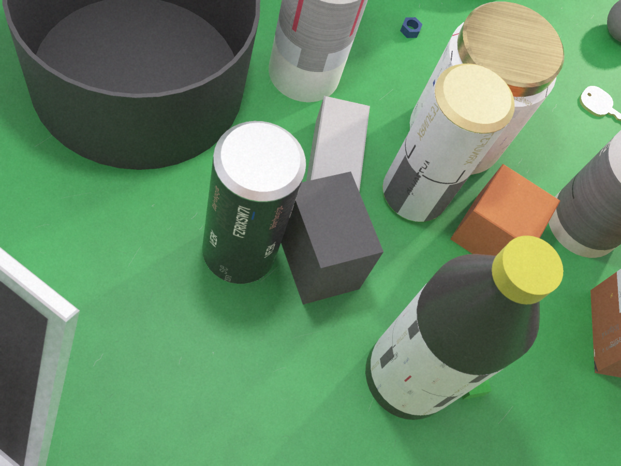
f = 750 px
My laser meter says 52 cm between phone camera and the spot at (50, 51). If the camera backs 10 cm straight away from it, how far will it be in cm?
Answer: 62 cm
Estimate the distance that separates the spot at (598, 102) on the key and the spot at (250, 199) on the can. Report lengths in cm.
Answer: 35 cm
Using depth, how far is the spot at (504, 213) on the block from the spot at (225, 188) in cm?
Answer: 20 cm
